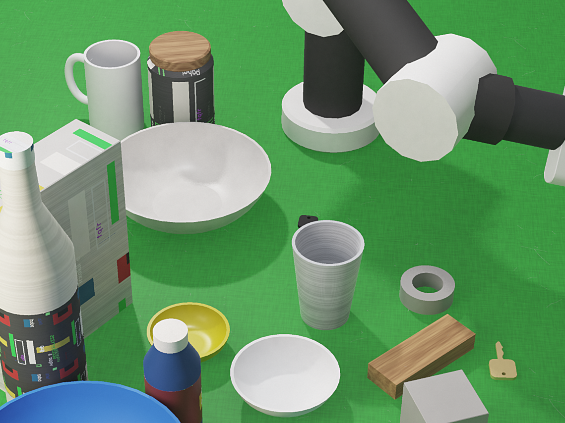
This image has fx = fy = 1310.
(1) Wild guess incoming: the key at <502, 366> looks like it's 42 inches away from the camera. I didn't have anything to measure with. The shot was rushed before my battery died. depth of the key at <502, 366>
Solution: 49.8 inches
